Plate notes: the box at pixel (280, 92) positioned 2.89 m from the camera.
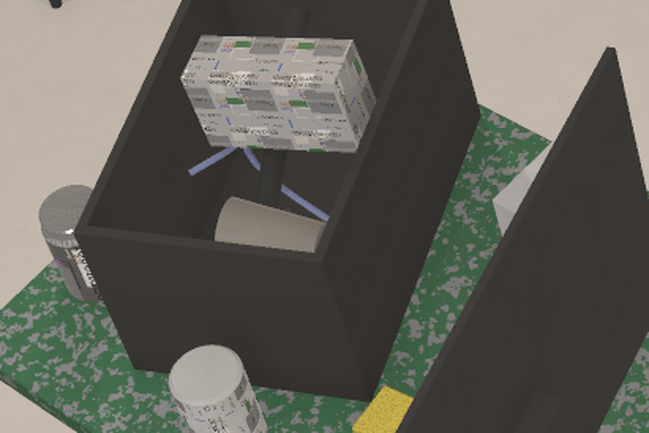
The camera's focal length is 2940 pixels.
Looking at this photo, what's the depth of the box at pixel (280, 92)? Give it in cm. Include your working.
Distance from the camera = 289.0 cm (from the question)
So the depth is 289.0 cm.
